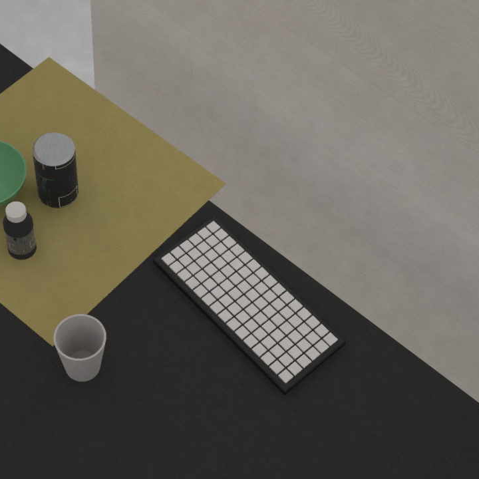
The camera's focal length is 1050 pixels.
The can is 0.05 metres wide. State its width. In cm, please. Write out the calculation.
Actual size = 5.0 cm (given)
There's nothing to calculate: the width is 5.0 cm.
